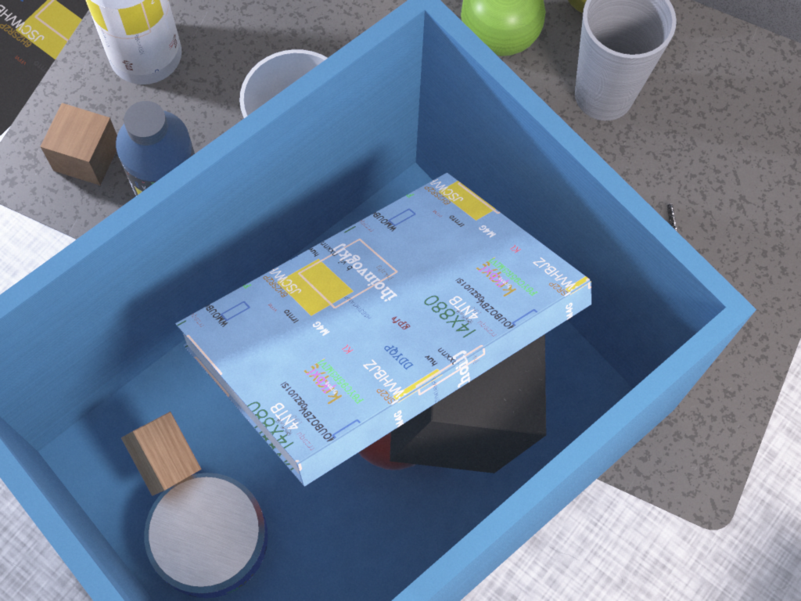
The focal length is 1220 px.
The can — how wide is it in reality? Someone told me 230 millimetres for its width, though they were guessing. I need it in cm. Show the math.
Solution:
Depth: about 85.9 cm
Endpoints: (153, 566), (259, 506)
Apparent size = sqrt((259 - 153)^2 + (566 - 506)^2) = 122 px
True size = depth * apparent size / focal length = 85.9 * 122 / 1220 = 8.6 cm
